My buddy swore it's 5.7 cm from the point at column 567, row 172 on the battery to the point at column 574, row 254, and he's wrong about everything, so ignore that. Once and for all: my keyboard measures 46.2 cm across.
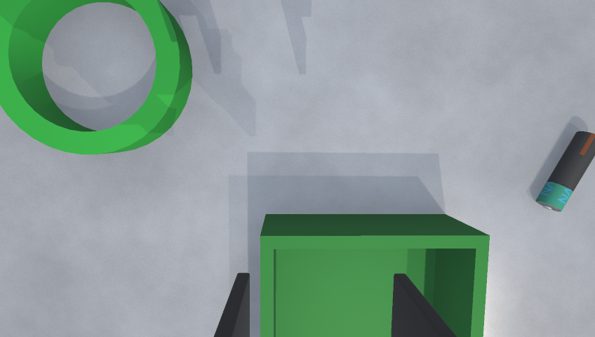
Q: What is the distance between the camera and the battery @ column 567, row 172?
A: 20.1 cm
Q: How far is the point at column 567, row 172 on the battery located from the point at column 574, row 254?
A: 6.1 cm
